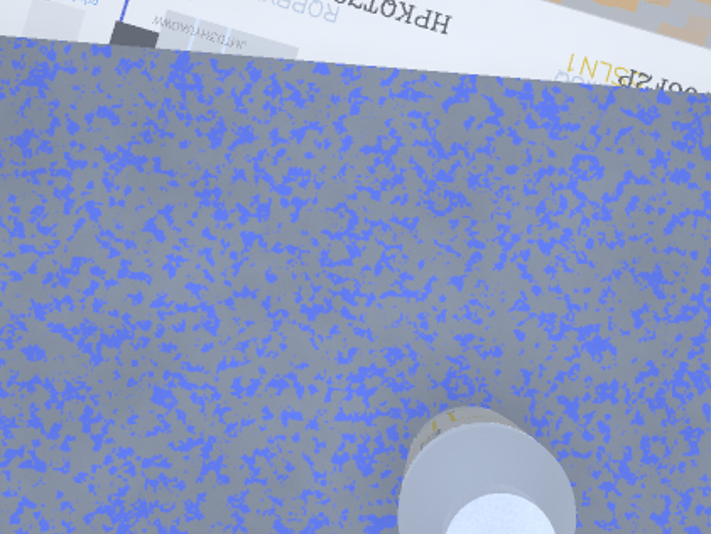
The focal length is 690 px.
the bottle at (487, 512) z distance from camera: 17.1 centimetres.
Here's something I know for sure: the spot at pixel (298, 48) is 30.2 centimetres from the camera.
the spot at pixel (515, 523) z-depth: 15.5 centimetres.
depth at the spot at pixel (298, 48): 30.2 centimetres.
